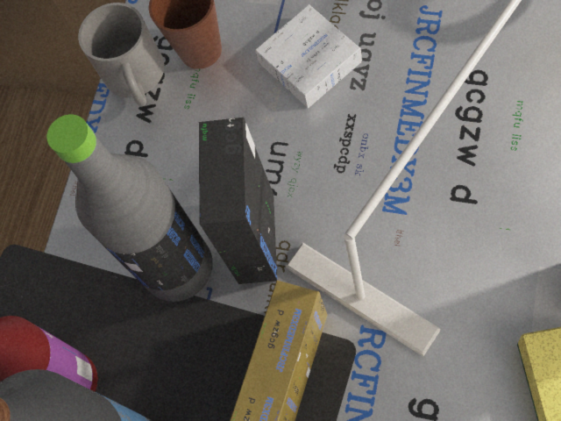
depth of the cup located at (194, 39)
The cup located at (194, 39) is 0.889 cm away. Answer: About 0.889 m, going by the photo. Is 0.889 cm a typo?
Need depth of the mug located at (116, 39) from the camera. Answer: around 0.963 m
